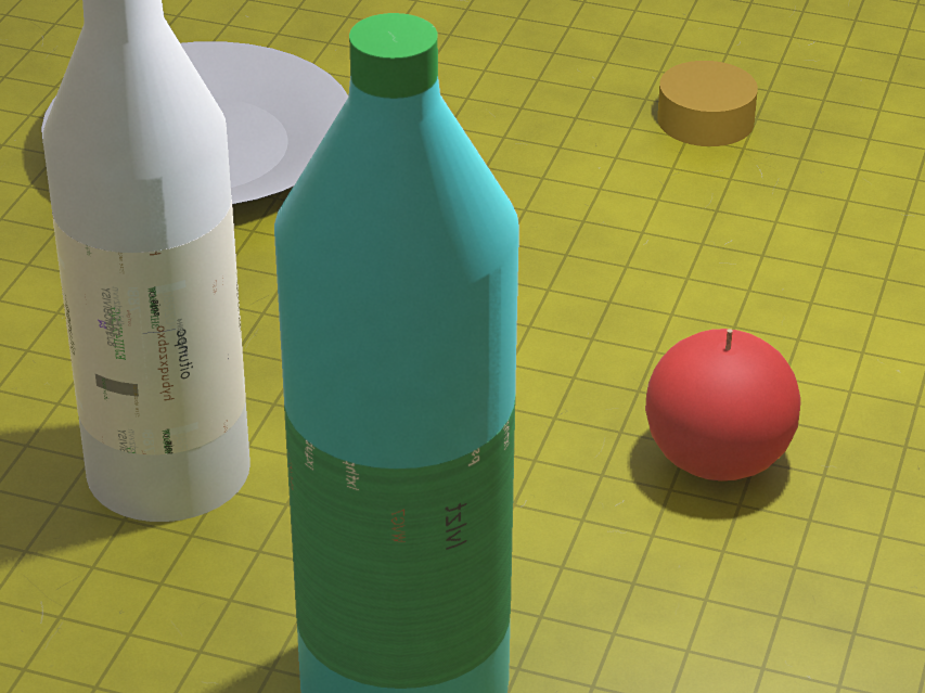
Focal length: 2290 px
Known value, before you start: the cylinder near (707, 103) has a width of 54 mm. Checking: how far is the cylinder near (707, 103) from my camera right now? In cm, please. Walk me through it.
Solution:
Actual size = 5.4 cm (your figure)
Edge pixels: (658, 100), (755, 106)
Apparent size = √((755 - 658)² + (106 - 100)²) = 97 px
Depth = focal length · actual size / apparent size = 2290 · 5.4 / 97 = 127.5 cm
